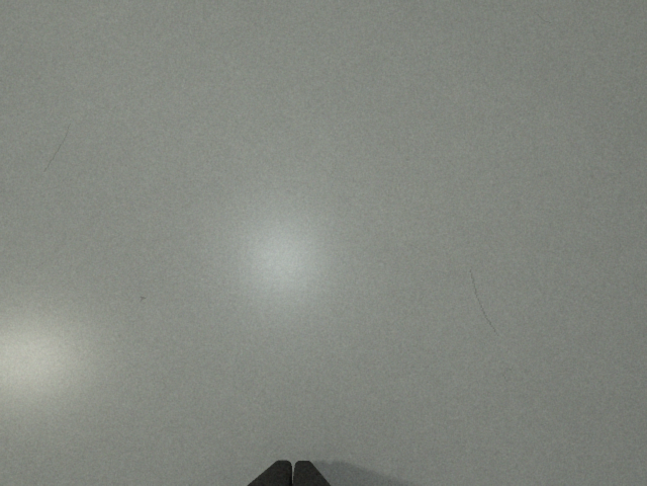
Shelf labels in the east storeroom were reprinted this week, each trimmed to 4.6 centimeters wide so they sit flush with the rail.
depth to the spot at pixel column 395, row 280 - 18.4 centimeters.
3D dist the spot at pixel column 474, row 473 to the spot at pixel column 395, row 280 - 7.8 centimeters.
